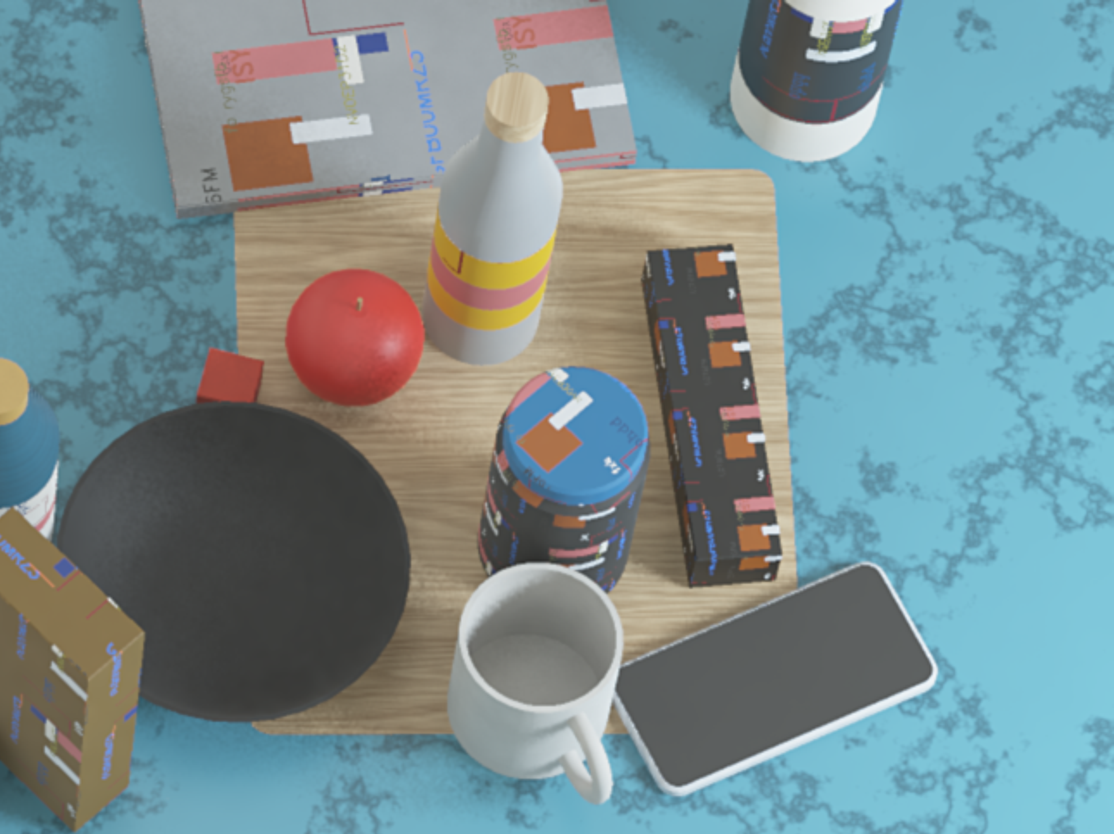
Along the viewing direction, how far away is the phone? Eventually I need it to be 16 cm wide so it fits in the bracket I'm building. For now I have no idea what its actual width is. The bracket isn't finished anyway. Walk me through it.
True size ≈ 7.6 cm
Endpoints: (743, 611), (800, 745)
Apparent size = √((800 − 743)² + (745 − 611)²) = 146 px
Focal length ≈ 8710 px
Distance = focal length × true size / apparent size = 8710 × 7.6 / 146 = 453.4 cm
